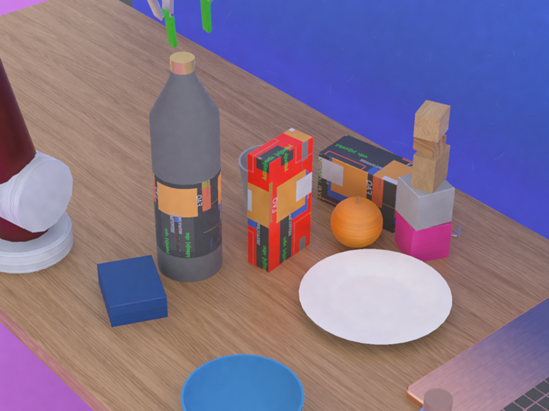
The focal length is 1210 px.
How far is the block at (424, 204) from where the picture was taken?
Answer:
Approx. 1.58 m.
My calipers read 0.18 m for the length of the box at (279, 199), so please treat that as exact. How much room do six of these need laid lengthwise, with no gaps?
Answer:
1.08 m.
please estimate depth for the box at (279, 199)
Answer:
Approx. 1.56 m.
